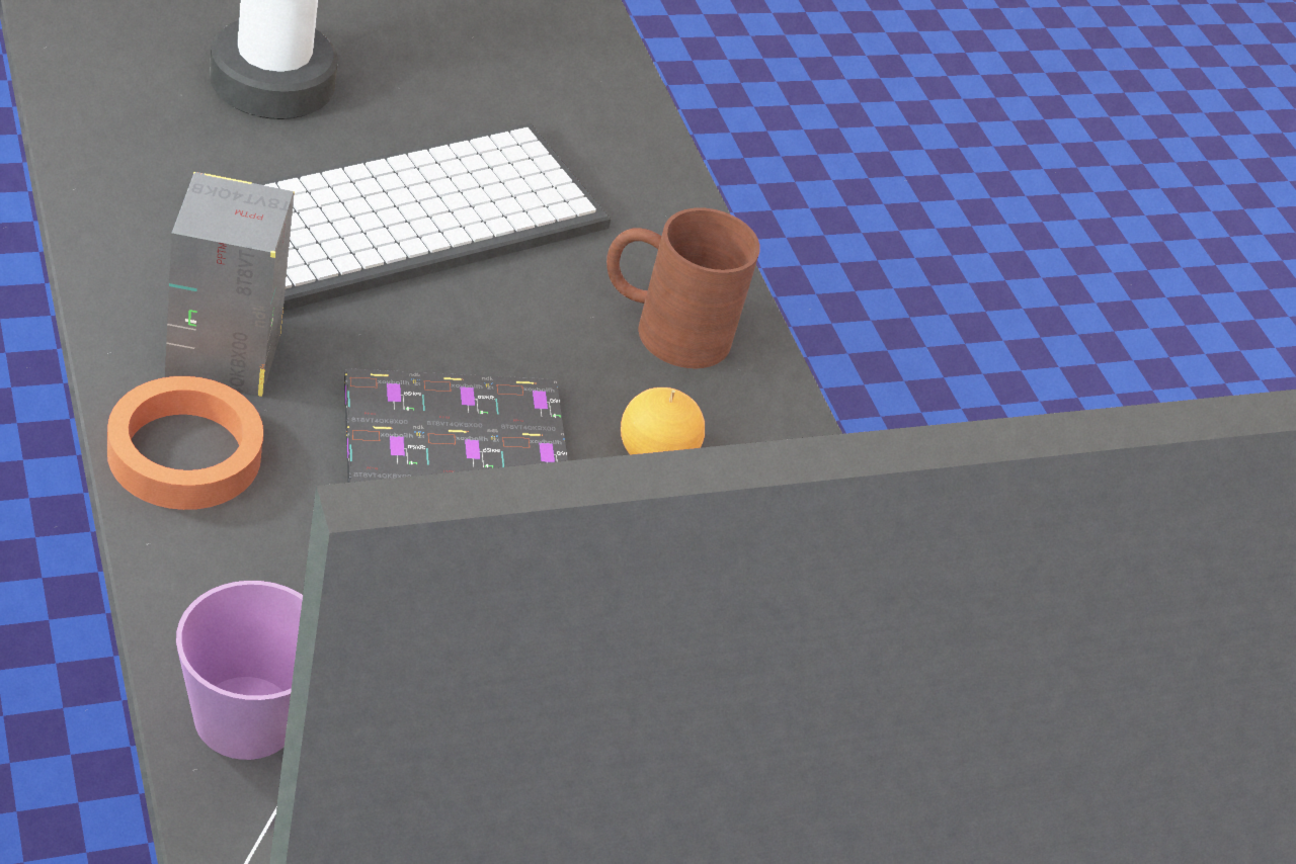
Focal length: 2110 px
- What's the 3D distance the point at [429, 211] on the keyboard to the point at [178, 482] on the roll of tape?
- Roughly 1.2 feet.
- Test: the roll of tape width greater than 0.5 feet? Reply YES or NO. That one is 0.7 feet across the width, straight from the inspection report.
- YES.
